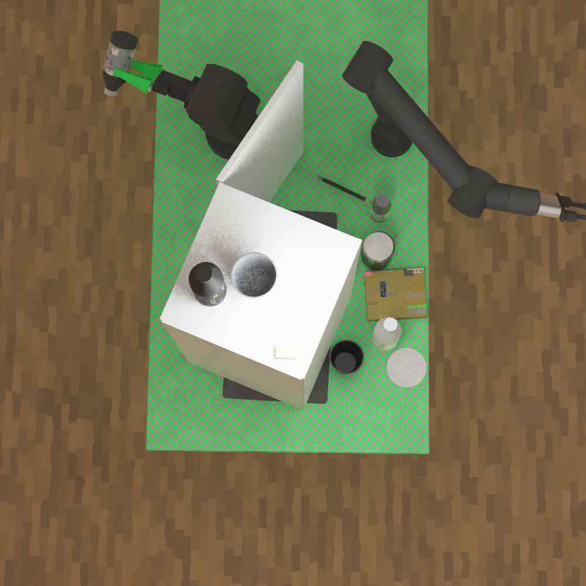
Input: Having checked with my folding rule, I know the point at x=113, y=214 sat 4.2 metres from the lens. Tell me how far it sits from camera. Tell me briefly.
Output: Depth: 4.2 metres.
